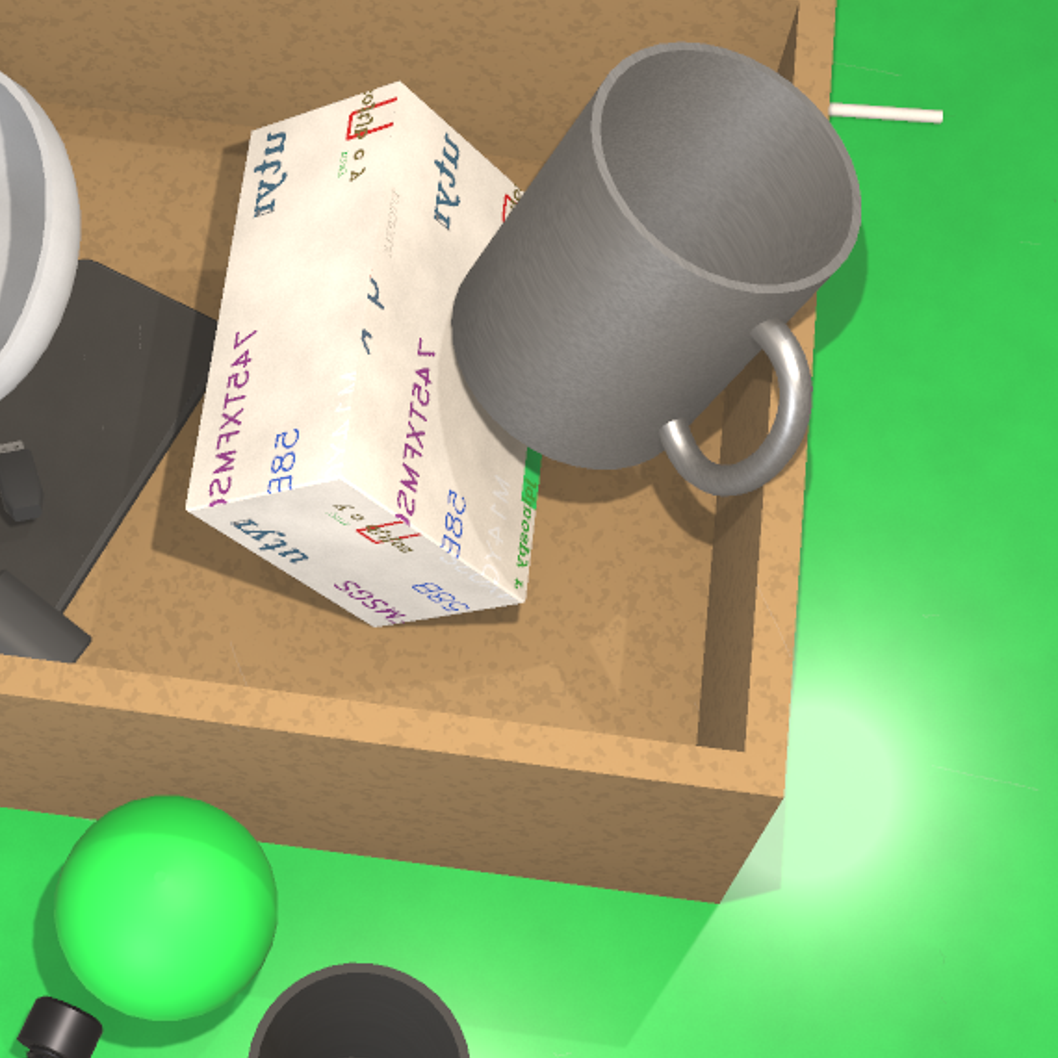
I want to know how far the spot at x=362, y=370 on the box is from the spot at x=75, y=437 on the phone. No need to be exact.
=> Straight line: 15 centimeters.
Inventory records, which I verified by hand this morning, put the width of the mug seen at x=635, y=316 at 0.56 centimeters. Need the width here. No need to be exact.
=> About 10 centimeters, going by the photo. Is 0.56 centimeters a typo?
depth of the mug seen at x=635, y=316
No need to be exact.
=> I'd estimate 72 centimeters.
